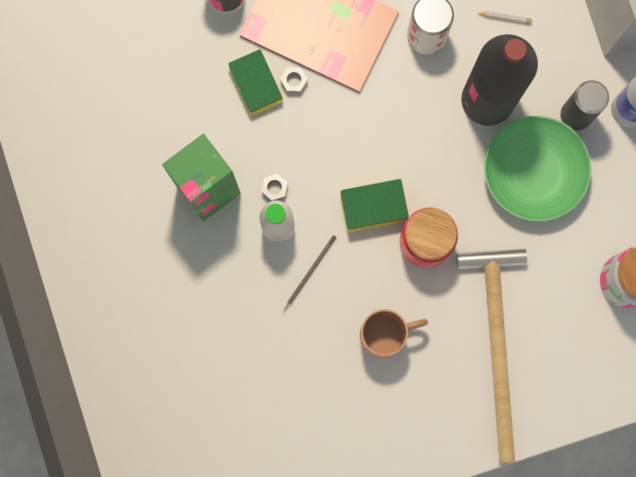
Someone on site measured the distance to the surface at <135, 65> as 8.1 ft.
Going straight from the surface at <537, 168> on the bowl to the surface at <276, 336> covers 1.9 ft.
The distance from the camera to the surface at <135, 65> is 8.1 ft.
